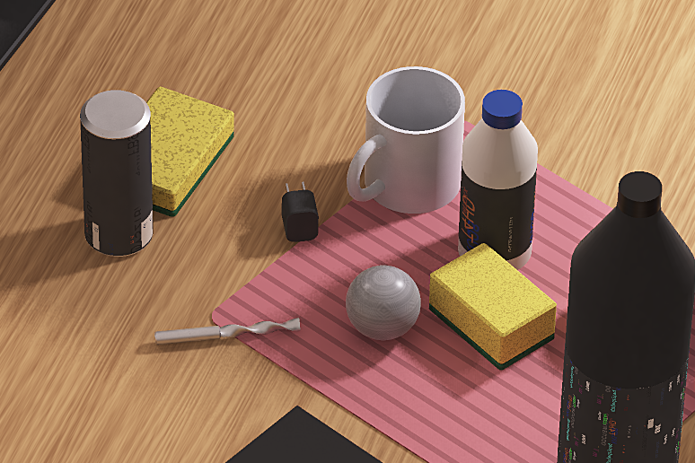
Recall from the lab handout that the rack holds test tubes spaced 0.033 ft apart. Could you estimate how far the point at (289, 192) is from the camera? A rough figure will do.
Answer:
Looks like 11 ft.
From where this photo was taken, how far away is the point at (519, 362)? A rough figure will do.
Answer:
11 ft from the camera.
